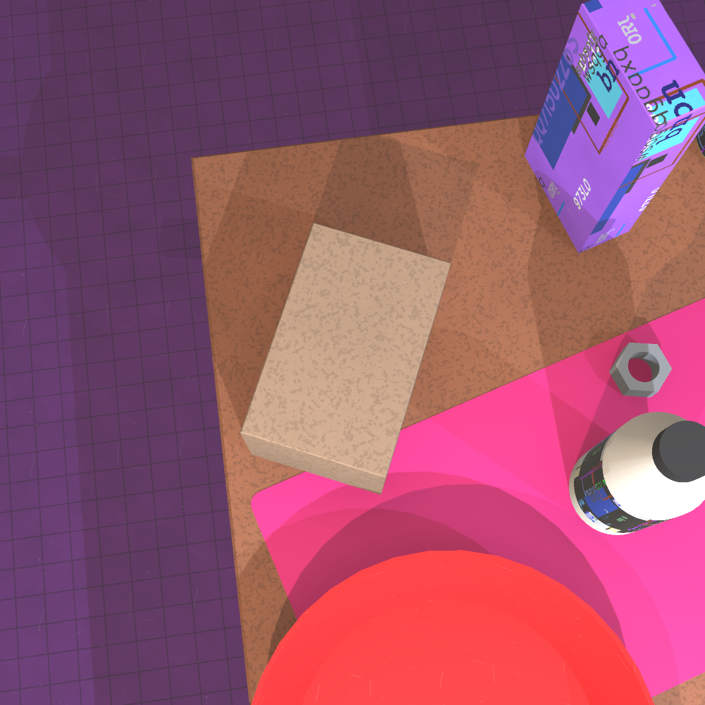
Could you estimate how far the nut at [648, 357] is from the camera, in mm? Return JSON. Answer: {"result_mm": 667}
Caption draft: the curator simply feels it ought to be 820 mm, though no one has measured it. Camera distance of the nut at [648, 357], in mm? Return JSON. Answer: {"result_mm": 667}
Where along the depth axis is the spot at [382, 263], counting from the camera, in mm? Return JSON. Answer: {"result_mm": 613}
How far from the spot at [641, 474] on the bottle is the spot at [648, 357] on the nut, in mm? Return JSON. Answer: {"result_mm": 152}
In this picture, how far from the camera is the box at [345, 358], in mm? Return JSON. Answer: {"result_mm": 597}
